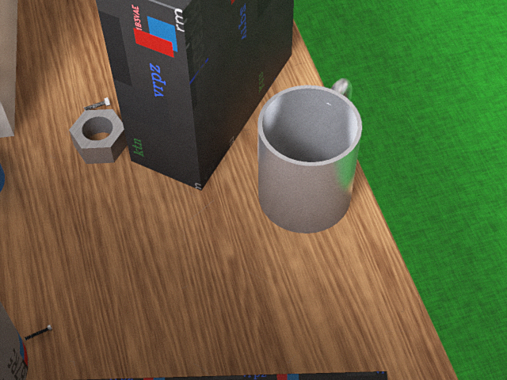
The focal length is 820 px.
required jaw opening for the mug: 6.8 centimetres
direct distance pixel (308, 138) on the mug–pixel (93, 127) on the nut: 17.4 centimetres
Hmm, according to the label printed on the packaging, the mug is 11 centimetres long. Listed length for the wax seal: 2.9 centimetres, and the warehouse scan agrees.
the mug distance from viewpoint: 62.9 centimetres
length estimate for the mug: 11 centimetres
